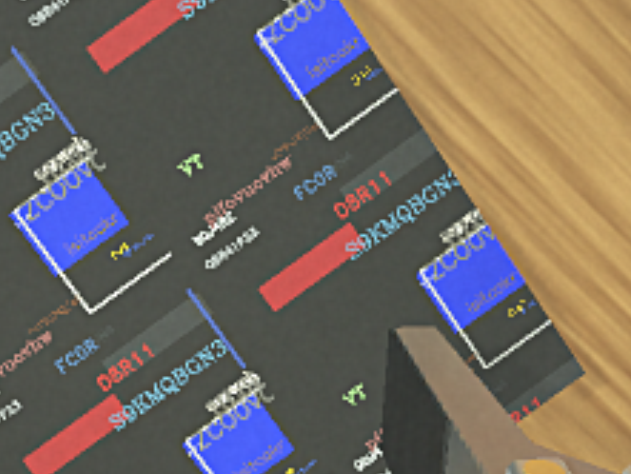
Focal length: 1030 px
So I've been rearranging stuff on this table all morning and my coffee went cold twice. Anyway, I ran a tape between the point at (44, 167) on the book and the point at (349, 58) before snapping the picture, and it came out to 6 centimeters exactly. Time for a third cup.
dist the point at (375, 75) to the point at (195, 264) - 5 centimeters
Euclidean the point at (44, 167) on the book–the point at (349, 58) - 6 centimeters
